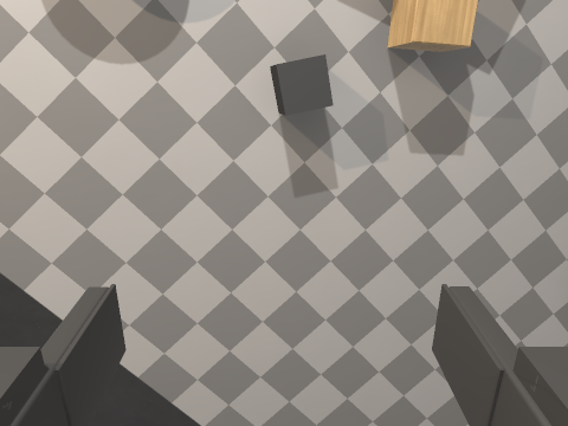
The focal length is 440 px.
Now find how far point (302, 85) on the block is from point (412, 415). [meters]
About 0.409 m.
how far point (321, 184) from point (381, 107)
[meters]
About 0.092 m.
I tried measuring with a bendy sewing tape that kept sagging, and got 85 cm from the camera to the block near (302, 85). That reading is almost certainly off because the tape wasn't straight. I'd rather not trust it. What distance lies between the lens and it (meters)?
About 0.361 m.
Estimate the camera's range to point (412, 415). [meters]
About 0.526 m.
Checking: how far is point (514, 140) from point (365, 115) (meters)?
About 0.16 m.
